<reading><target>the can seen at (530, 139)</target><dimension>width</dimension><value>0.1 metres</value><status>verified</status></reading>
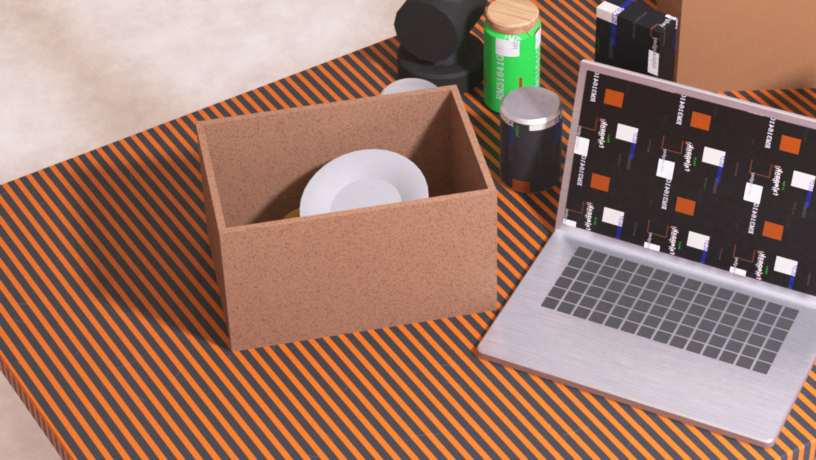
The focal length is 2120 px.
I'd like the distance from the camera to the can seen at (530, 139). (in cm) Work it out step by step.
Physical size ≈ 10.0 cm (as stated)
Edge pixels: (499, 139), (561, 140)
Apparent size = sqrt((561 - 499)^2 + (140 - 139)^2) = 62 px
Distance from the camera = focal length * physical size / apparent size = 2120 * 10.0 / 62 = 341.9 cm
